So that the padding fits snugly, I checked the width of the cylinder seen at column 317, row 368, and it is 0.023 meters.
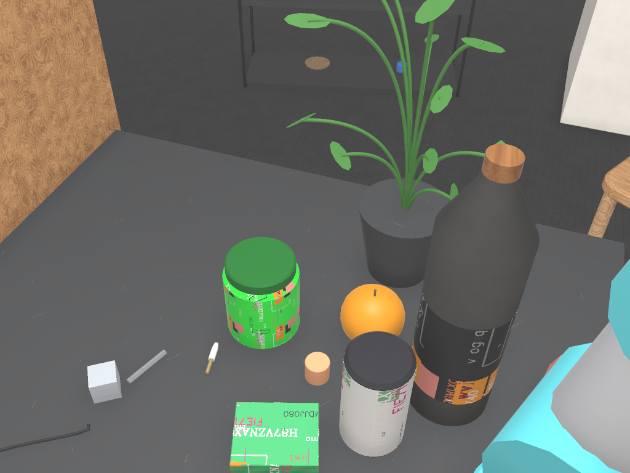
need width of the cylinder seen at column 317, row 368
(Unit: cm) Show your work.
Actual size ≈ 2.3 cm, as given
No estimate is needed, so the answer is 2.3 cm.
